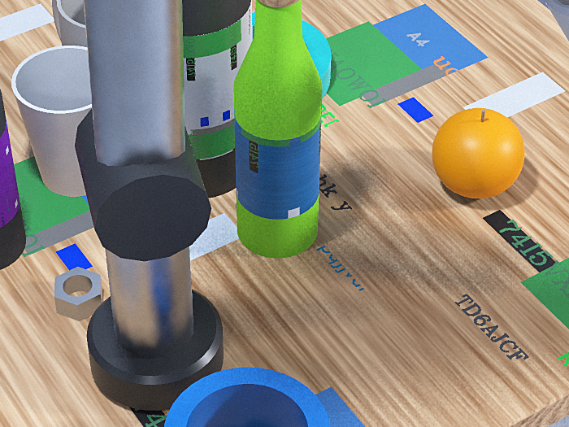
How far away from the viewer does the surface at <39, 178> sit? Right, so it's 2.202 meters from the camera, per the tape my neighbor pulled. 2.202 meters
